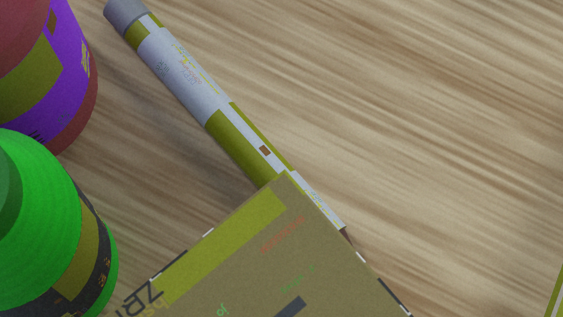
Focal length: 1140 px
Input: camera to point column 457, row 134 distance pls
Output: About 37.3 cm
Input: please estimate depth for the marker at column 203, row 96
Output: About 36.4 cm
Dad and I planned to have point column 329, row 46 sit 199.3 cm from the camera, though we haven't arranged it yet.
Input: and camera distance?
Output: About 38.2 cm
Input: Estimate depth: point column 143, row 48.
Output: About 37.1 cm
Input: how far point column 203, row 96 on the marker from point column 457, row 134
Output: About 8.4 cm
